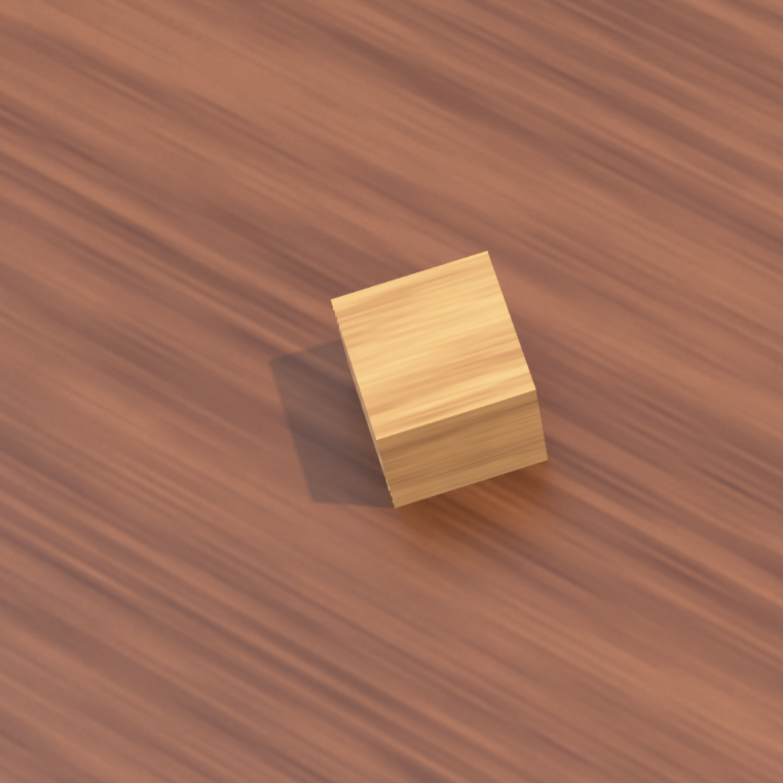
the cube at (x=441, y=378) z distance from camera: 55.2 cm
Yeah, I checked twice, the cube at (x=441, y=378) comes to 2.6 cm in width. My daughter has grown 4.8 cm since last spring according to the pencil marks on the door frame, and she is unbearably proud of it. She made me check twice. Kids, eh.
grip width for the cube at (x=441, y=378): 2.6 cm
